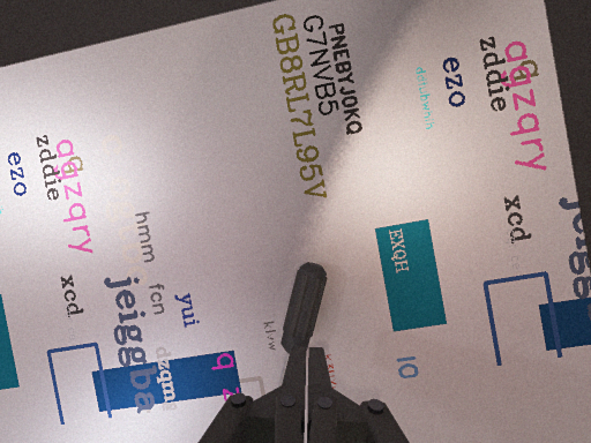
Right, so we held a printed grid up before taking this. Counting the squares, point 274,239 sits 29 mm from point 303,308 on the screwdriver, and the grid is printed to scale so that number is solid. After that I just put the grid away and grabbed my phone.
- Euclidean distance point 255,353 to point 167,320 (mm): 39
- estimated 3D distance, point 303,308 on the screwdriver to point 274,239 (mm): 29
